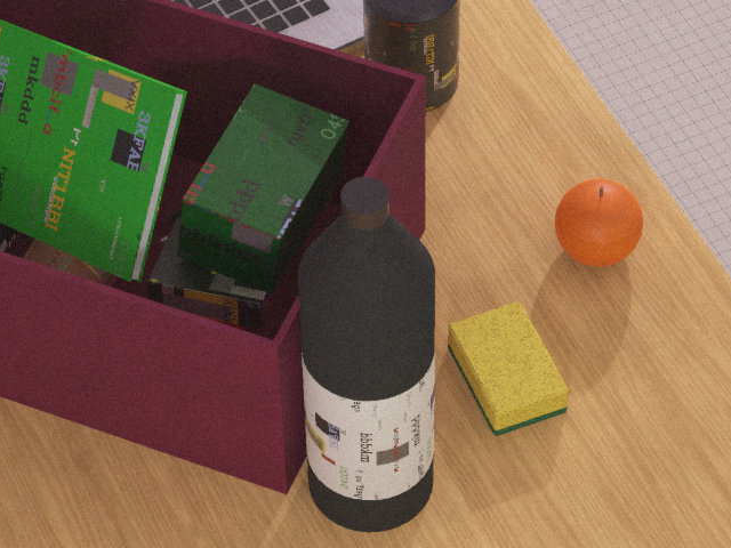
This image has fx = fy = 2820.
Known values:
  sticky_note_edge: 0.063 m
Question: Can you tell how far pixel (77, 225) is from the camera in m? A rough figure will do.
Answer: 2 m

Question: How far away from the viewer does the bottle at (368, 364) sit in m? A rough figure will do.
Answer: 1.8 m

